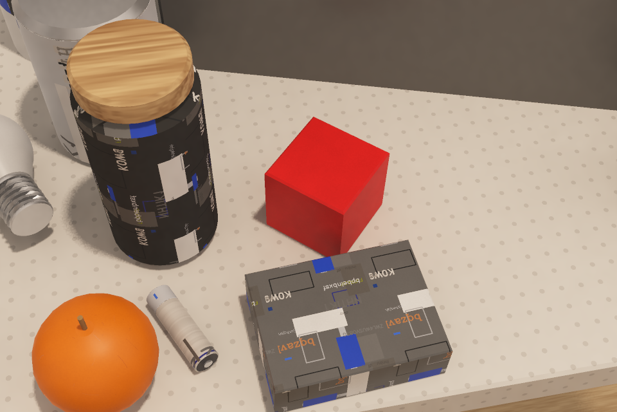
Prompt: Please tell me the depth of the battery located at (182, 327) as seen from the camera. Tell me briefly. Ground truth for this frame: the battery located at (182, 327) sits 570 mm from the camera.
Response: That's given as 570 mm.

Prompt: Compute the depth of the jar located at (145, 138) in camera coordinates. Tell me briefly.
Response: 496 mm.

